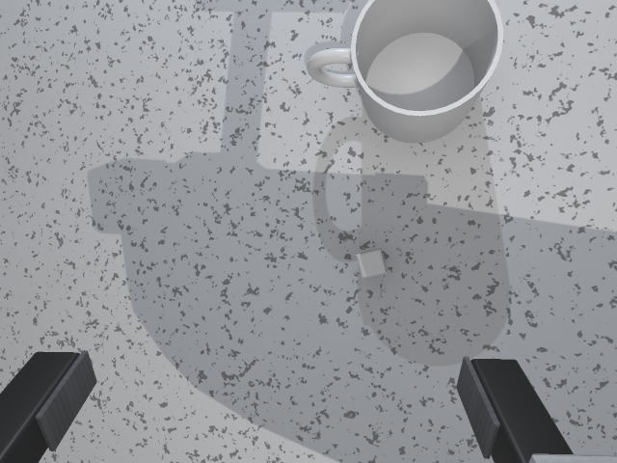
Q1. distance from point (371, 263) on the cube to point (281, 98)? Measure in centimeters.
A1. 16.4

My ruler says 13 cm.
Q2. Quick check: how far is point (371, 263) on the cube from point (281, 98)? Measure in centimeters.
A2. 13

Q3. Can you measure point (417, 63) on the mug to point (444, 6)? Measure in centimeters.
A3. 3.9

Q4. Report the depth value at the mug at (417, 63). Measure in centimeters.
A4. 26

